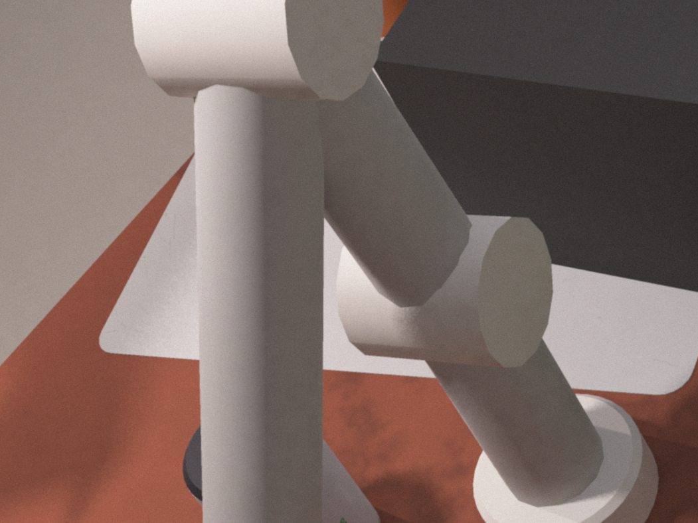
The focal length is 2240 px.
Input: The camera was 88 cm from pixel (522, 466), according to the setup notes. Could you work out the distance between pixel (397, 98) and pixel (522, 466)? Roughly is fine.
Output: 18 cm
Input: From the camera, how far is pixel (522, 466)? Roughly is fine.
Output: 88 cm
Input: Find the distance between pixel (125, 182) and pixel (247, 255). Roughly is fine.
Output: 141 cm
